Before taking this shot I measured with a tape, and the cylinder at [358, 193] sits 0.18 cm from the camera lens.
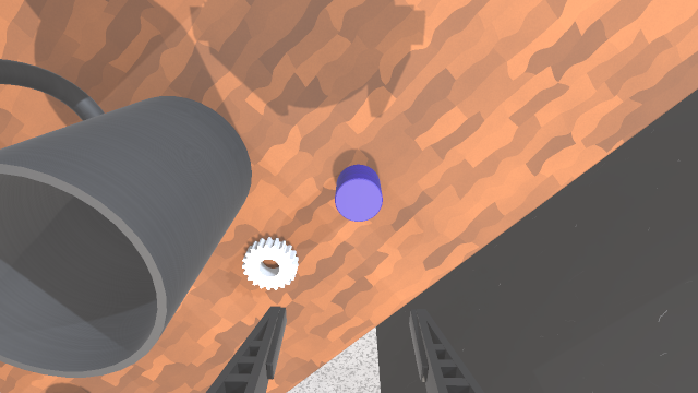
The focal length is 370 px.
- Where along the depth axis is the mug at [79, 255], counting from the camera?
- approximately 17.8 cm
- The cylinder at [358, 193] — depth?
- Roughly 20 cm. The 0.18 cm figure must have the wrong number or unit.
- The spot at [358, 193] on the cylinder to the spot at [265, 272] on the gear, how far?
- approximately 8.8 cm
